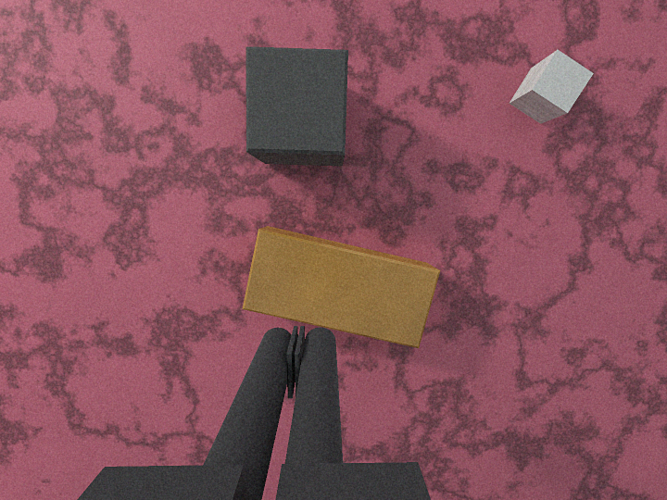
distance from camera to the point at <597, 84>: 6.9 inches
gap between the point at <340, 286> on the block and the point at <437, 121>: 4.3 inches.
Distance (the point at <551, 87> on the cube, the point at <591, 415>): 7.9 inches
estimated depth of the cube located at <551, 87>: 6.5 inches
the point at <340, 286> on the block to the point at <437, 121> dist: 4.3 inches
